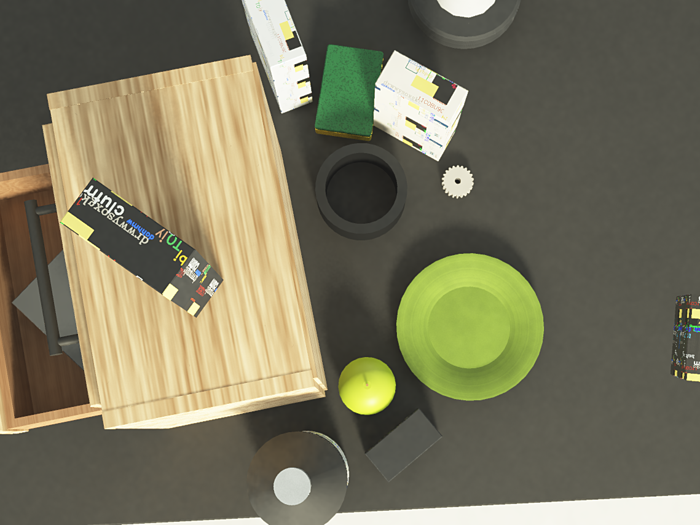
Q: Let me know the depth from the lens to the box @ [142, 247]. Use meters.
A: 0.85 m
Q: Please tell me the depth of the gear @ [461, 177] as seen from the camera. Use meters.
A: 1.37 m
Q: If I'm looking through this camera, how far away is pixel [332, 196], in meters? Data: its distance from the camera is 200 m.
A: About 1.38 m, going by the photo. Is 200 m a typo?
